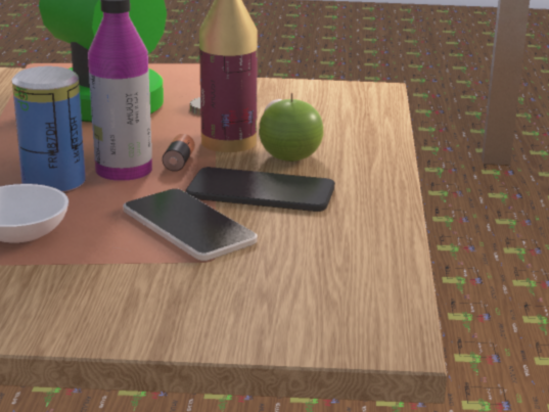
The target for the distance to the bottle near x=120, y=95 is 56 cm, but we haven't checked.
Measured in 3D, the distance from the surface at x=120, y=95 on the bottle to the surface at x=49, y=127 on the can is 8 cm.
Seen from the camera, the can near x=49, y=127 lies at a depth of 109 cm.
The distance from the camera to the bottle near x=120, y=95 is 112 cm.
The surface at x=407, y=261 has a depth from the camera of 100 cm.
